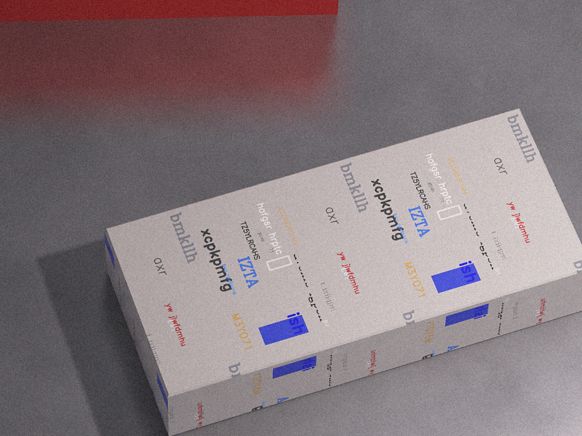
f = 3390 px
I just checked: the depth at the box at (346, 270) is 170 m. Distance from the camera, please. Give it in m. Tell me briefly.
That 170 m doesn't fit this picture. I'd estimate 1.44 m.
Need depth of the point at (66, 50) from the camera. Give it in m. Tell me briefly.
1.54 m.
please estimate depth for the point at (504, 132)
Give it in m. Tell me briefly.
1.48 m or so.
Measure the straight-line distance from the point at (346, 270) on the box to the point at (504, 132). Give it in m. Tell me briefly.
Just about 0.1 m.
